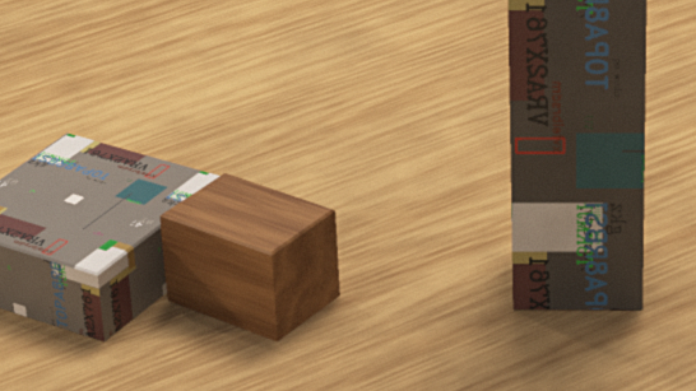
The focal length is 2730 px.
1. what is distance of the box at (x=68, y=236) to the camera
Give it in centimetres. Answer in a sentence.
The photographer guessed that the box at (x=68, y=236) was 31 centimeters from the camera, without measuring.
I'd estimate 99.5 centimeters.
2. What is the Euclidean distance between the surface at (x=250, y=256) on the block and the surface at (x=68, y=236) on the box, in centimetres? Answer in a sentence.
I get 7.2 centimeters.
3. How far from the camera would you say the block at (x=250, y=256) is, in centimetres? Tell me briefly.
About 97 centimeters.
